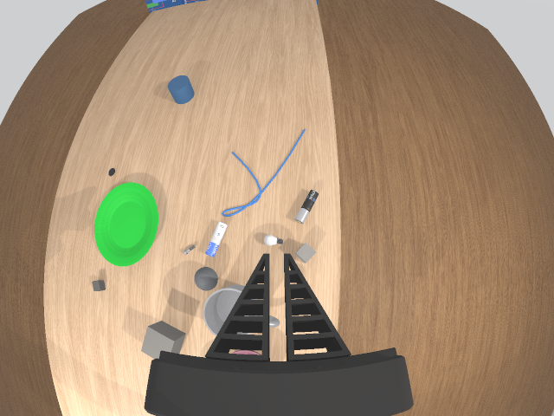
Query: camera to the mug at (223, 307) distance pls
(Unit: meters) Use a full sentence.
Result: The distance from the camera to the mug at (223, 307) is 0.38 meters.
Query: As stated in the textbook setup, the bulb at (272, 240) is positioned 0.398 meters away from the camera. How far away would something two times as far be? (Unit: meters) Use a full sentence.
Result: Going by the figure you gave, it's 0.796 meters.
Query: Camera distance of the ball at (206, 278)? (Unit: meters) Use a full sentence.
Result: The camera is separated from the ball at (206, 278) by 0.357 meters.
